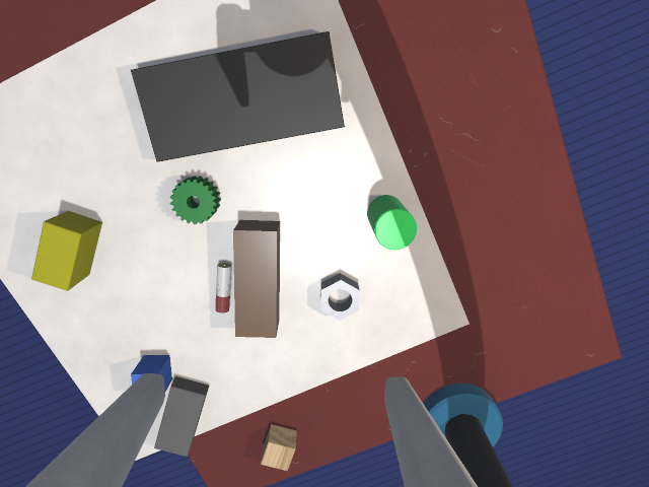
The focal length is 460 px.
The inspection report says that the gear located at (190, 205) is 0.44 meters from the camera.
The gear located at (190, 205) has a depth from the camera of 0.44 meters.
